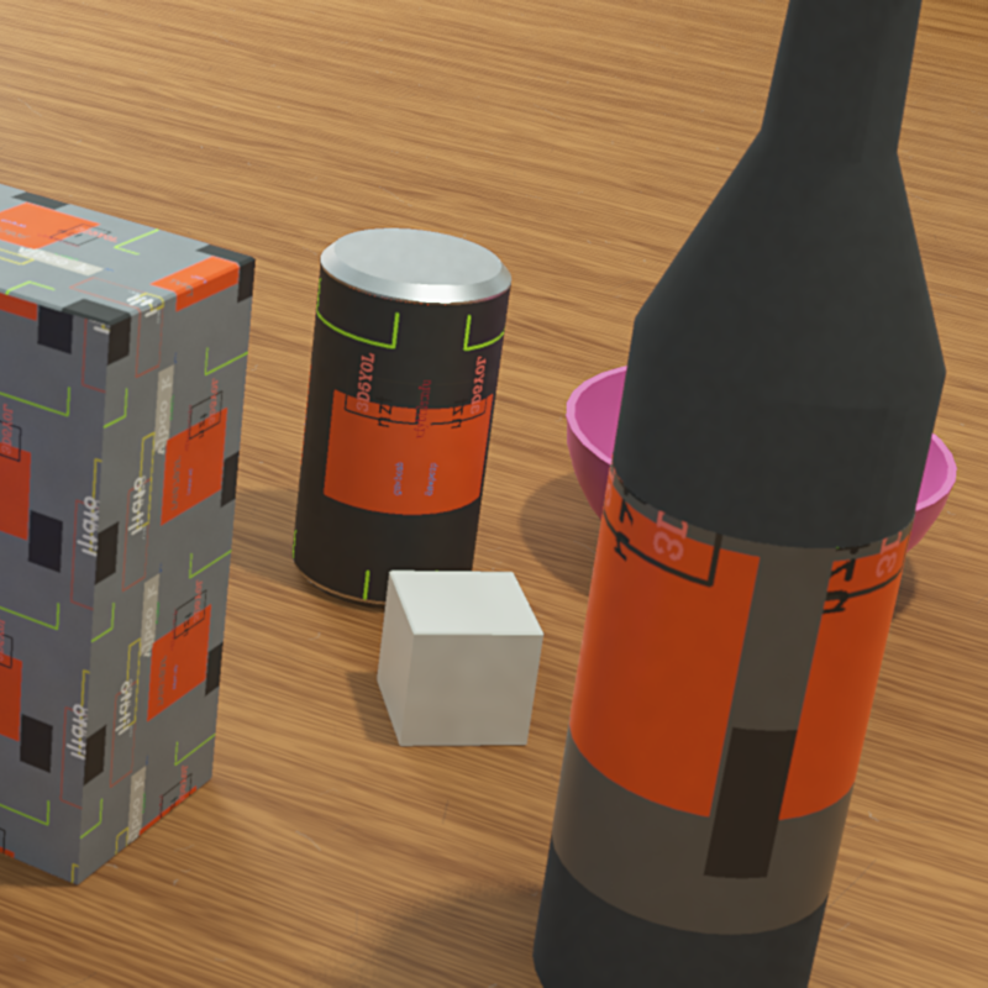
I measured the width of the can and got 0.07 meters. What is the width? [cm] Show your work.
Physical size ≈ 7.0 cm (given)
Answer: 7.0 cm
